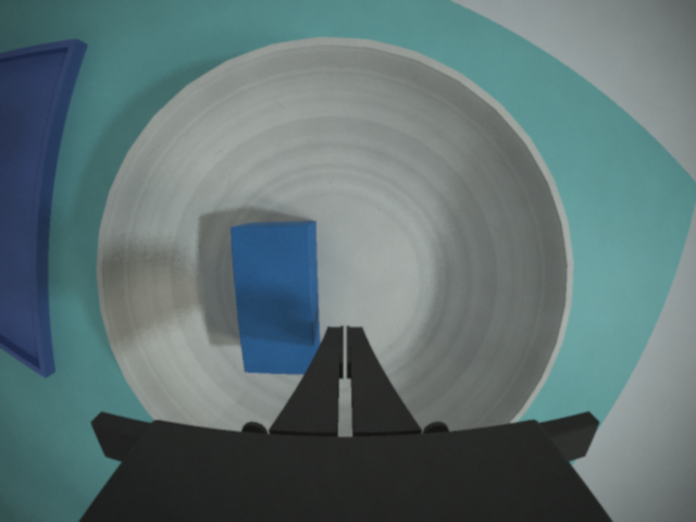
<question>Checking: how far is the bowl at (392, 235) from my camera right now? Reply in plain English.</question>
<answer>Maybe 144 mm.</answer>
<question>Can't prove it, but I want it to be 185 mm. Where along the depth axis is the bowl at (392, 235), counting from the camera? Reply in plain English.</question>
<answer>Maybe 144 mm.</answer>
